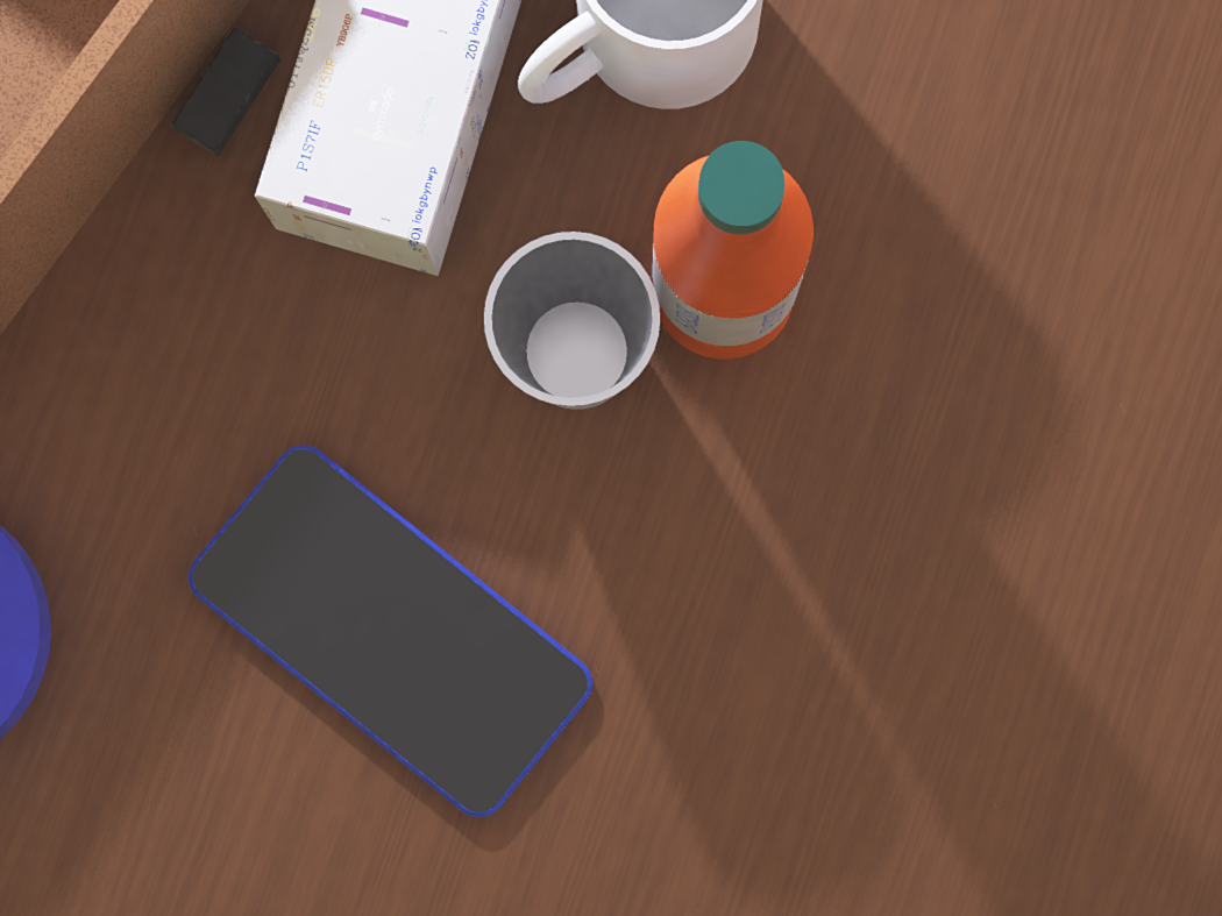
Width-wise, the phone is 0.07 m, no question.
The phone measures 0.07 m across.
